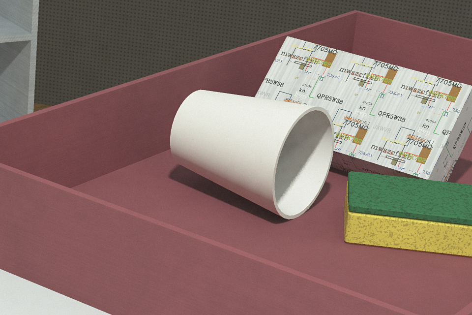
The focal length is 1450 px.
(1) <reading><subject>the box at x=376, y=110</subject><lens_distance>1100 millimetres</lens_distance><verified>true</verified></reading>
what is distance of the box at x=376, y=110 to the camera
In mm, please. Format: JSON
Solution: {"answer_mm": 1100}
